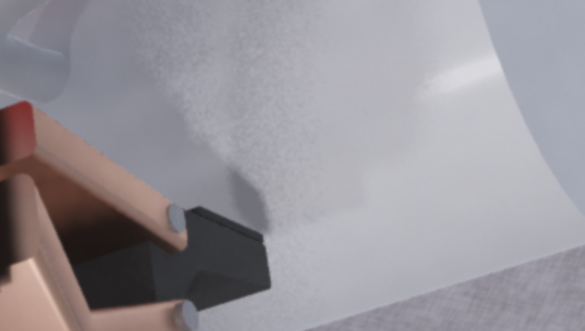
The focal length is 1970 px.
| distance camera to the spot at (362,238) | 13.7 inches |
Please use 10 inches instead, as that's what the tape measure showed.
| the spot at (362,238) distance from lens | 10 inches |
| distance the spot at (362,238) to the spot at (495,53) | 1.3 inches |
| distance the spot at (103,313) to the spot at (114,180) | 0.6 inches |
